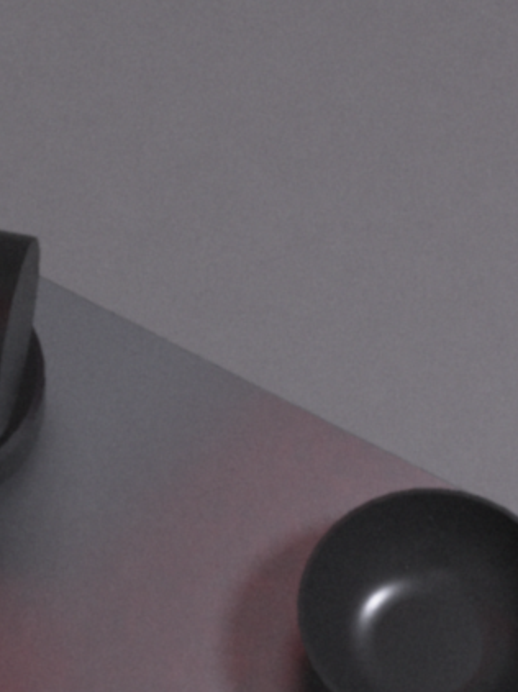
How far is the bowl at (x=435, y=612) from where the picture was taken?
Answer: Depth: 2.1 metres.
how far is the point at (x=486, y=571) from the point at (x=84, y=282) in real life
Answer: ~0.98 metres
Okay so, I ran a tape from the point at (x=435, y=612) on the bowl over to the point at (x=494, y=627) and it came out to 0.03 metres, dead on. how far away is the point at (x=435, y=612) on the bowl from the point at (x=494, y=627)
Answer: It's 0.03 metres, as stated.
